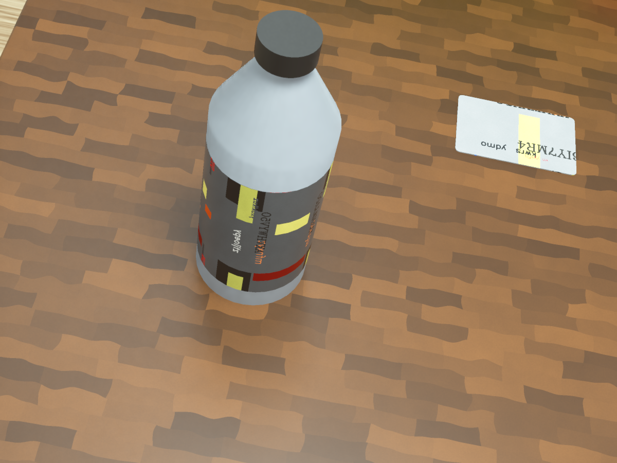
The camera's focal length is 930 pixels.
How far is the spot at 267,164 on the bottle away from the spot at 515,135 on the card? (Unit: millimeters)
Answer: around 273 mm
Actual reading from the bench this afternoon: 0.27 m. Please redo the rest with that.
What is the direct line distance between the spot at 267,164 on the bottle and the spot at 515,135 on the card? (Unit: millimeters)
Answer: 270 mm
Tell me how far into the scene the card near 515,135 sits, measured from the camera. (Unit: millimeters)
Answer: around 650 mm
